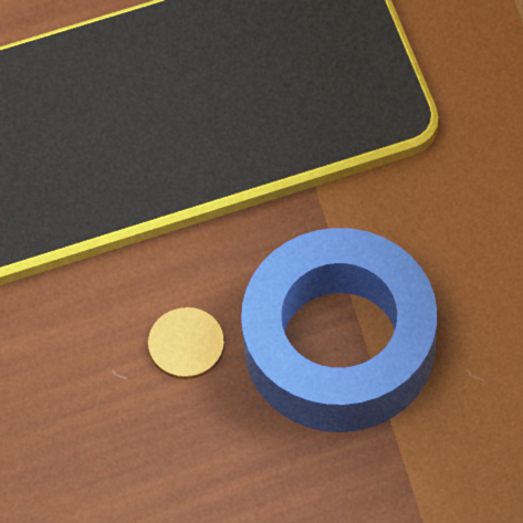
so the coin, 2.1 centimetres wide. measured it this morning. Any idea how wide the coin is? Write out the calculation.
Actual size = 2.1 cm, as given
No estimate is needed, so the answer is 2.1 cm.
